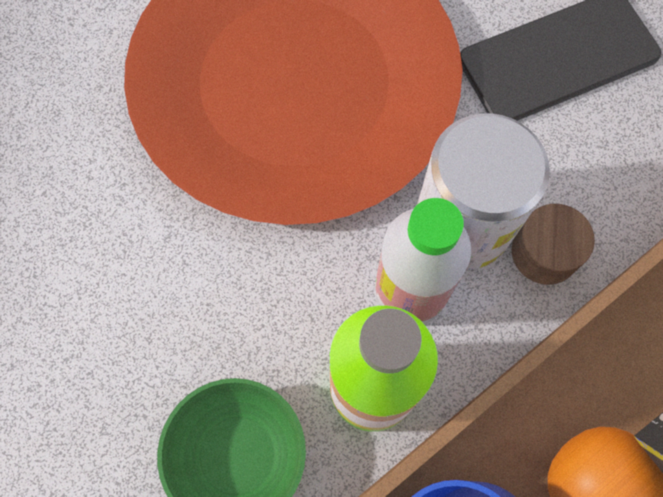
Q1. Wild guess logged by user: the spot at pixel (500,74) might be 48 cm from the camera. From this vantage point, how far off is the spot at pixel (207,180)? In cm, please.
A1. 56 centimetres.

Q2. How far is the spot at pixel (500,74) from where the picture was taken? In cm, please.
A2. 59.8 centimetres.

